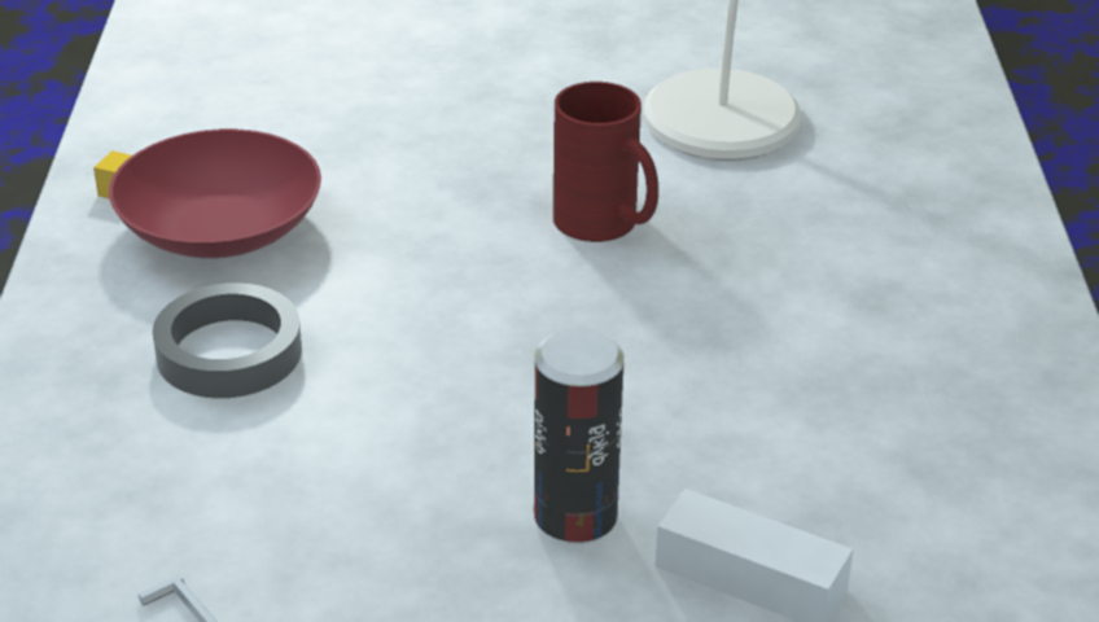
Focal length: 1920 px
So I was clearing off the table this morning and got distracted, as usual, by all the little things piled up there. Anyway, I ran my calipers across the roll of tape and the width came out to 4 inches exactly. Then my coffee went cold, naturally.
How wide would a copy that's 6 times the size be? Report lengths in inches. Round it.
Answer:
24 inches
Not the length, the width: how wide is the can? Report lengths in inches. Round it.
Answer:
2 inches
